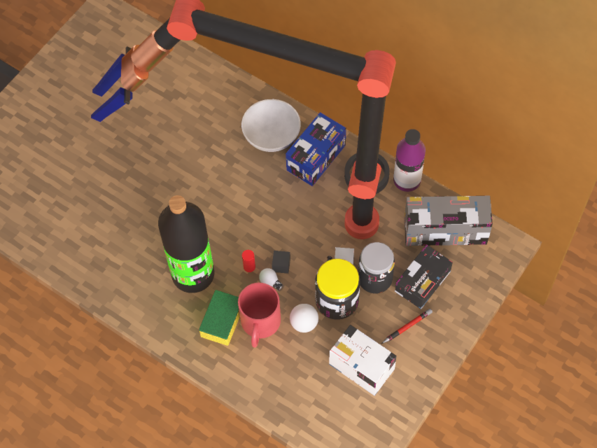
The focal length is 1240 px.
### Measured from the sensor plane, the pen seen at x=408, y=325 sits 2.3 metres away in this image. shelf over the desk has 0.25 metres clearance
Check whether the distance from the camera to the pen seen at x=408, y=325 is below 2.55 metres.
Yes.

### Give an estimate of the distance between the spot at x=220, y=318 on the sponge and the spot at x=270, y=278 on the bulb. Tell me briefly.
0.12 metres

